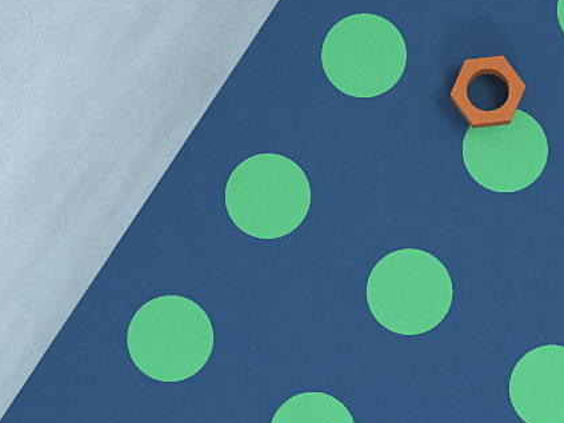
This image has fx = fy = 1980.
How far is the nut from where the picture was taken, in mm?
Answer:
Roughly 388 mm.
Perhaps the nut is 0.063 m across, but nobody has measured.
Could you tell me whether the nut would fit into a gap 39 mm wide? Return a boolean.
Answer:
True
